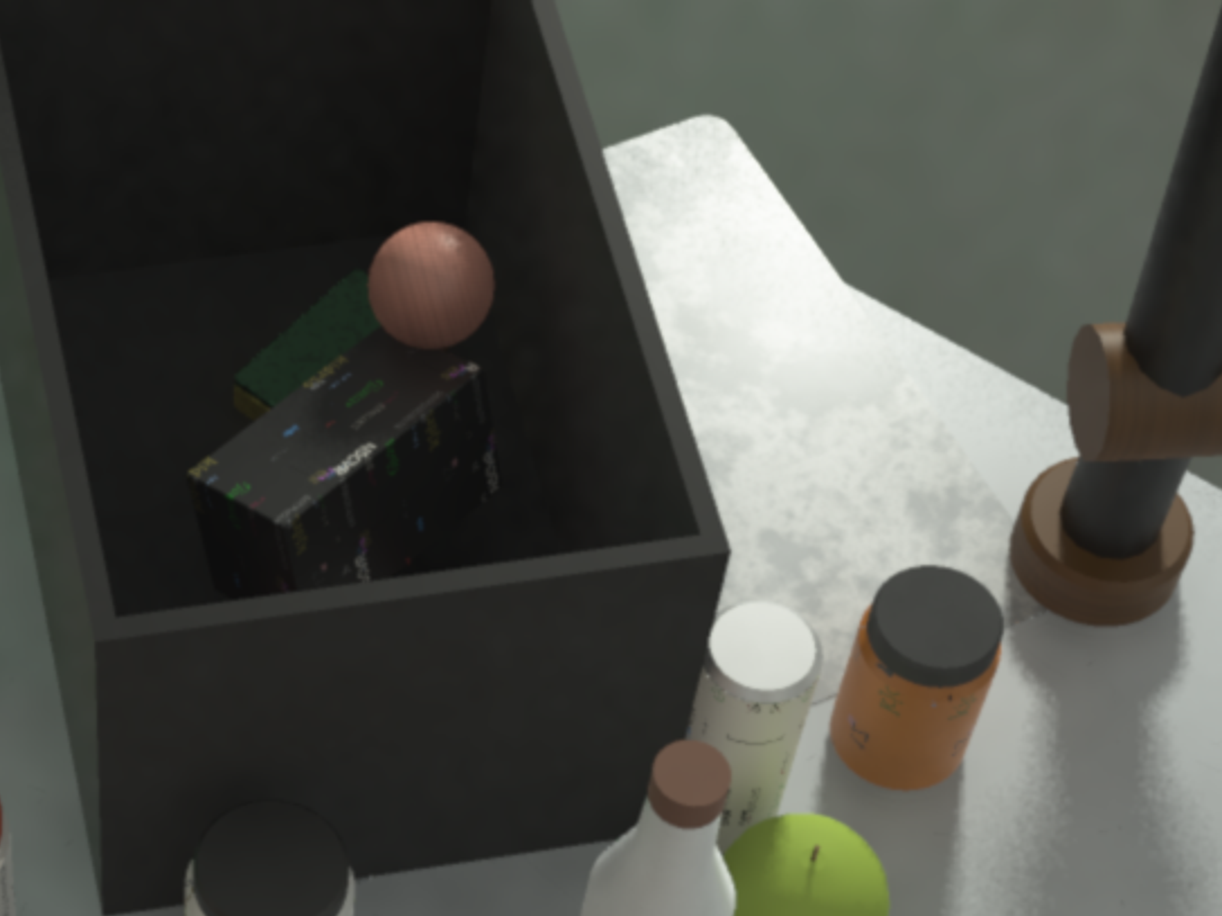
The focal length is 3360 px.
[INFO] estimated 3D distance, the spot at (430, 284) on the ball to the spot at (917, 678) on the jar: 0.28 meters
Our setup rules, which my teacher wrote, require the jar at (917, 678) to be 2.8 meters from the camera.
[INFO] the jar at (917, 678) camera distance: 1.48 meters
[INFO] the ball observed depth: 1.5 meters
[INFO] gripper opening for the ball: 0.05 meters
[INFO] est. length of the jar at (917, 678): 0.11 meters
